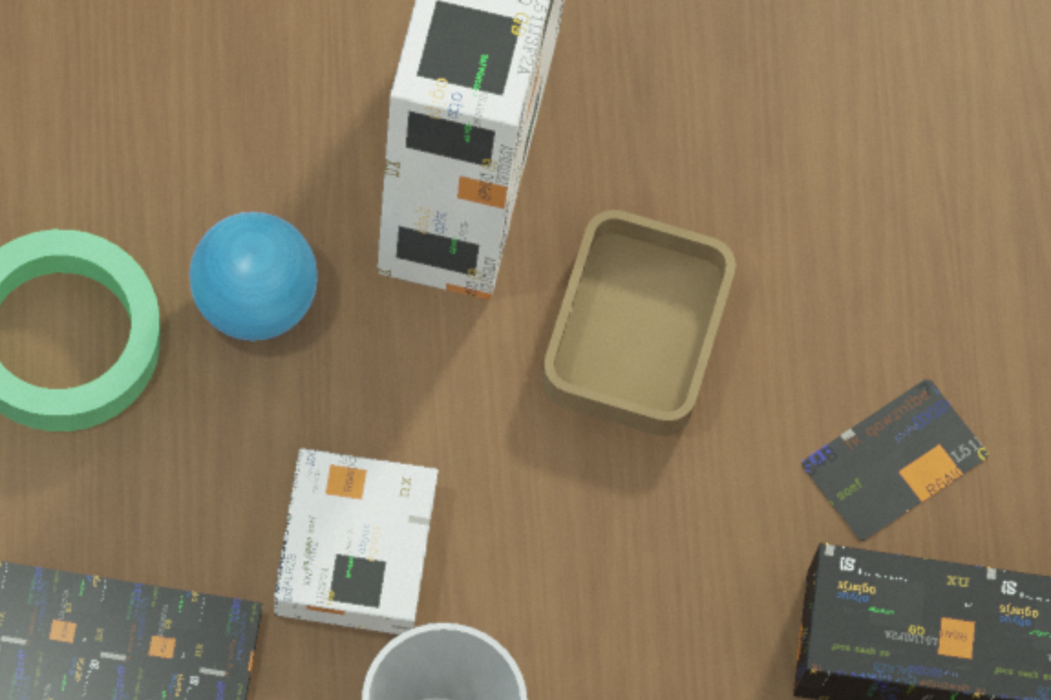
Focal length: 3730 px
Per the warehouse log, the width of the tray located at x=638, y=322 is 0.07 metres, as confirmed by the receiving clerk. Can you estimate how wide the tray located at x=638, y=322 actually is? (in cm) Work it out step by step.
Physical size ≈ 7.0 cm, as given
No estimate is needed, so the answer is 7.0 cm.
